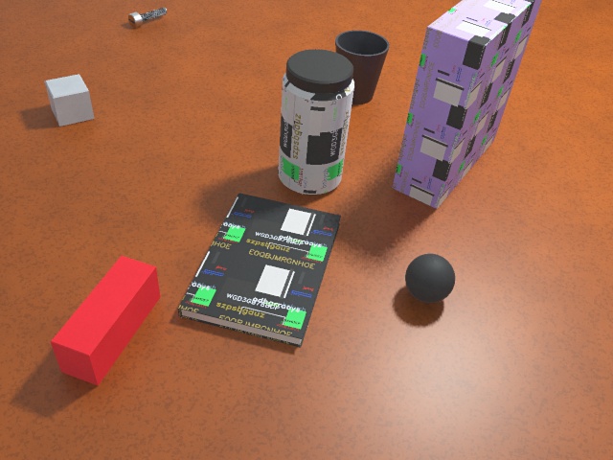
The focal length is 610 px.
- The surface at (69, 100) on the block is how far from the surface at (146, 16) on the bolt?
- 29.1 cm
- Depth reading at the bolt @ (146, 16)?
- 98.7 cm
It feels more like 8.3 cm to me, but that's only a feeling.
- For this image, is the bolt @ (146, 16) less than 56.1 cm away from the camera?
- nope
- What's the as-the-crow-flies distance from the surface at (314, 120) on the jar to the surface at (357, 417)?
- 30.1 cm
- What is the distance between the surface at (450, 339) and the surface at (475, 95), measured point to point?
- 24.9 cm
